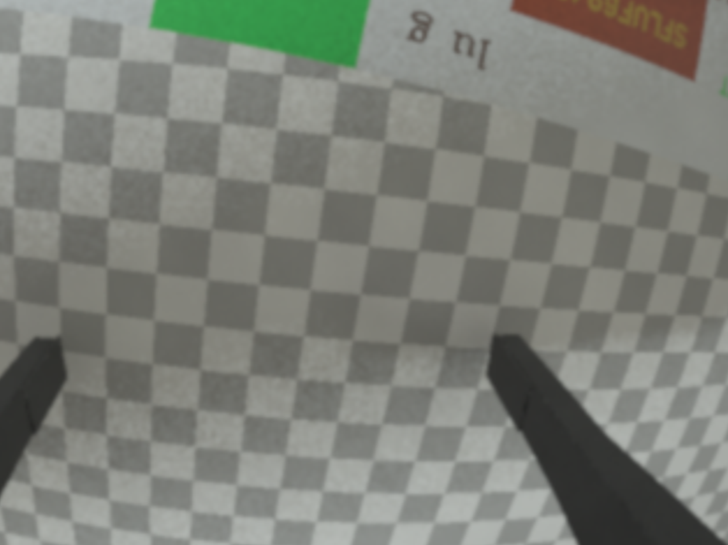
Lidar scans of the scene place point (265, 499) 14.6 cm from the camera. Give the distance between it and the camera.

14.6 cm

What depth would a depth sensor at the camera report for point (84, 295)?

12 cm

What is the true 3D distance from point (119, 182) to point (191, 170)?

1.6 cm

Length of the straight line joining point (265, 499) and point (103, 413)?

4.8 cm

